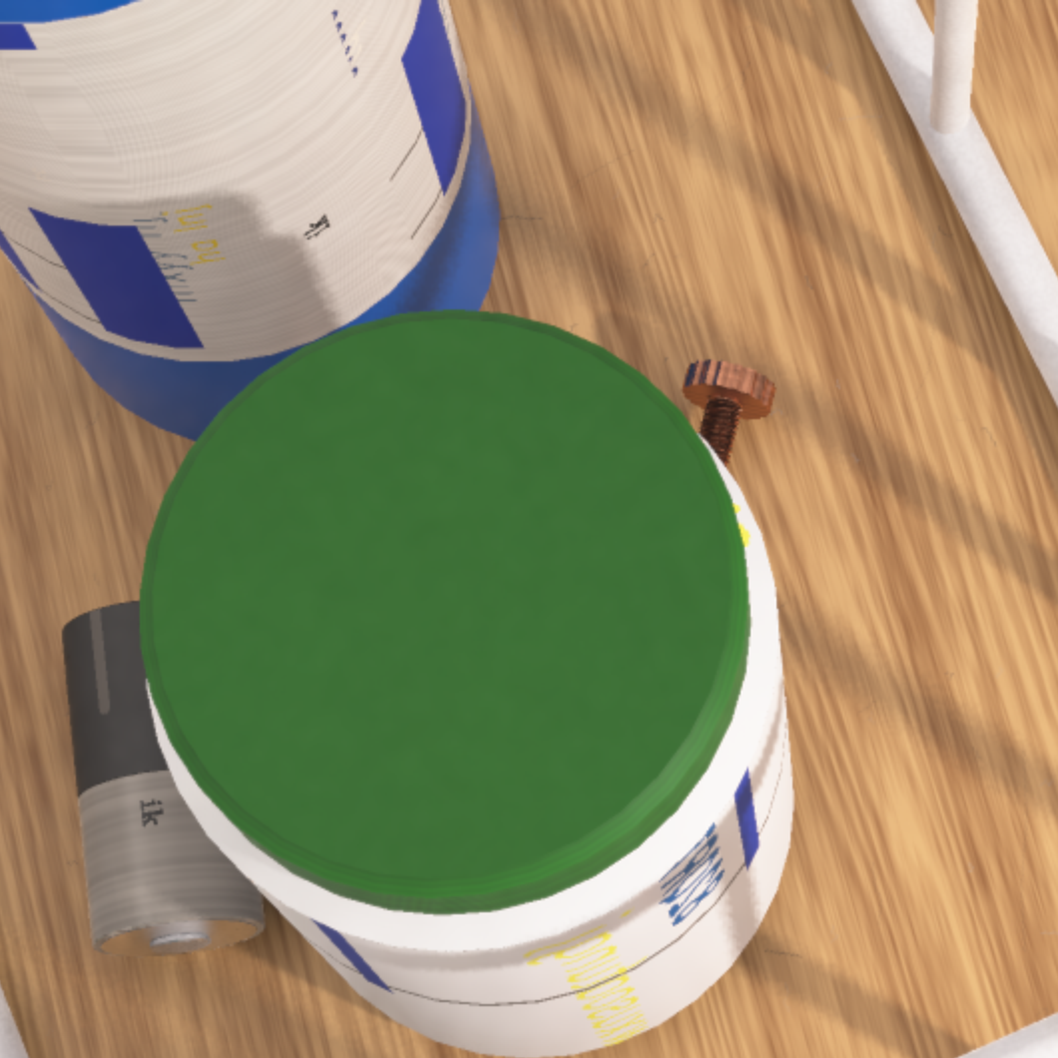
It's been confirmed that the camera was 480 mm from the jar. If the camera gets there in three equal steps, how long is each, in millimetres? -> 160 mm
